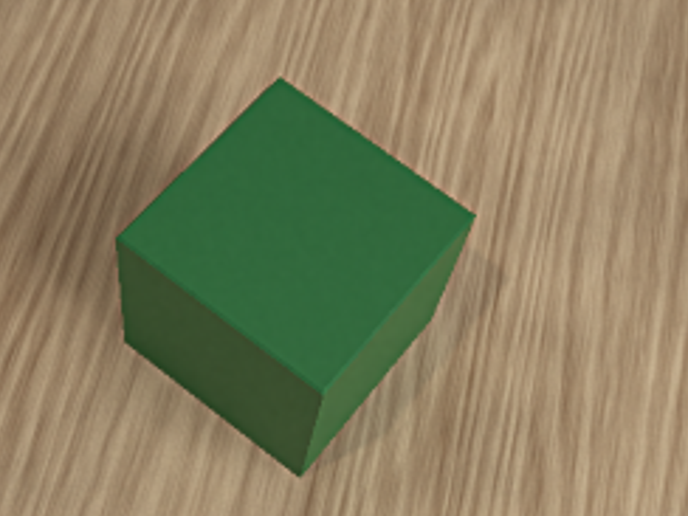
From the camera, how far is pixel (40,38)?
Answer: around 14.1 in
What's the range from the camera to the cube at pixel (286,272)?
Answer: around 10.6 in
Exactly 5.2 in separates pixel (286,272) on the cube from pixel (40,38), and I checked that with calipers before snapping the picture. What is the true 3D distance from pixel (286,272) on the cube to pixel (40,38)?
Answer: 5.2 in
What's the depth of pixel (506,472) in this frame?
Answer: around 12.4 in
